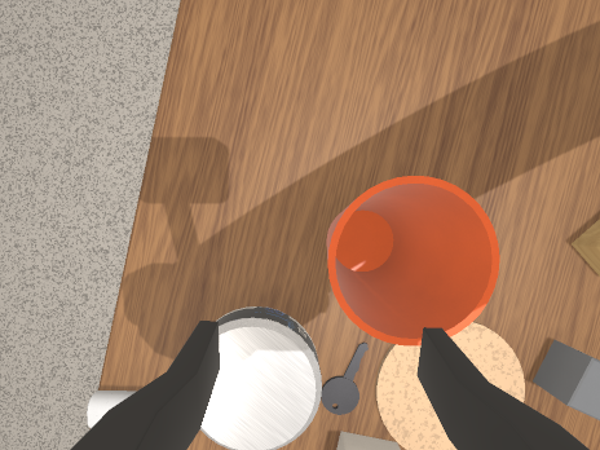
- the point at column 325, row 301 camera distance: 24.6cm
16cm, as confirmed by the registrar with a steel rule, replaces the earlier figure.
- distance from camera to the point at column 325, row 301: 16cm
